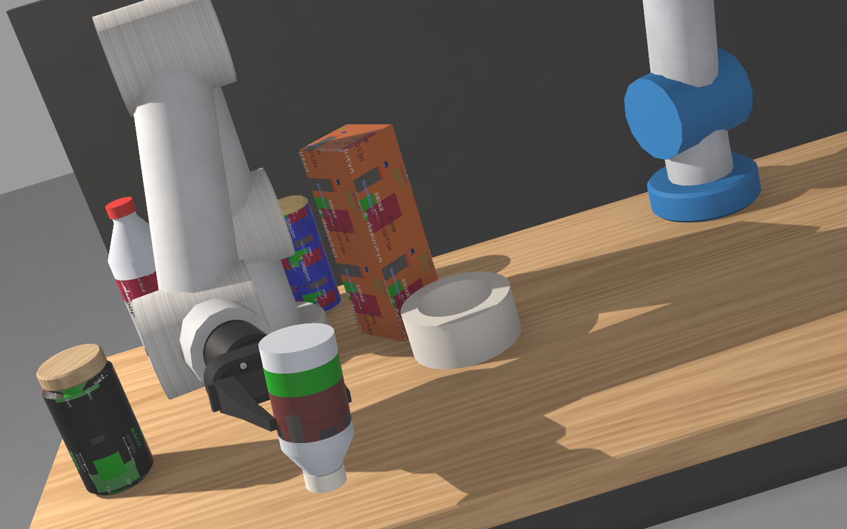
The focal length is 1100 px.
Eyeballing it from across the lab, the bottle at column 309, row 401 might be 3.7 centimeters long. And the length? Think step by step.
Depth ≈ 78.0 cm
Edges: (293, 325), (328, 491)
Apparent size = √((328 - 293)² + (491 - 325)²) = 170 px
Actual size = depth × apparent size / focal length = 78.0 × 170 / 1100 = 12.1 cm
